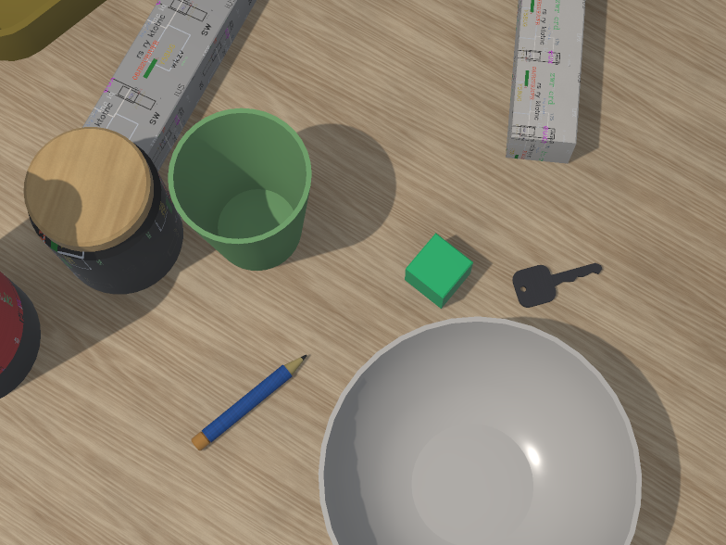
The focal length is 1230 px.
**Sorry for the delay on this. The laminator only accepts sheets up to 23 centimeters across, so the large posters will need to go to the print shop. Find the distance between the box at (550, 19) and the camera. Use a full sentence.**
Along the camera's viewing axis, the box at (550, 19) is 80.7 centimeters out.

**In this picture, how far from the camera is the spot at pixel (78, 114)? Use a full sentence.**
The distance from the camera to the spot at pixel (78, 114) is 83.8 centimeters.

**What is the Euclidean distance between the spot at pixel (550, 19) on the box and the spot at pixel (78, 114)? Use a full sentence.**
Measured in 3D, the distance from the spot at pixel (550, 19) on the box to the spot at pixel (78, 114) is 32.4 centimeters.

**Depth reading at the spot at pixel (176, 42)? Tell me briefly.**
The depth of the spot at pixel (176, 42) is 81.1 centimeters.

